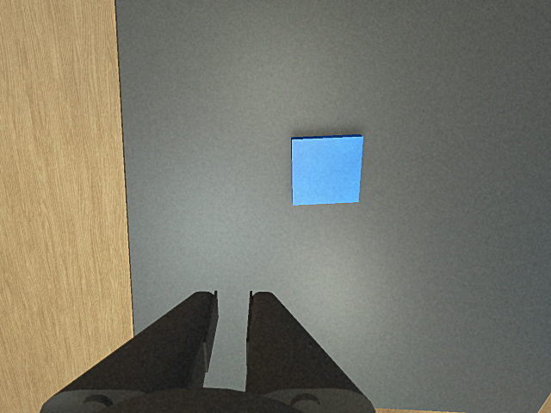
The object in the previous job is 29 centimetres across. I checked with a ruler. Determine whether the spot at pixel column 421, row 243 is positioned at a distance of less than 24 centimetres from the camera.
No

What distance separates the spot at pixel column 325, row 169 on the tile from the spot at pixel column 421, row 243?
Around 13 centimetres

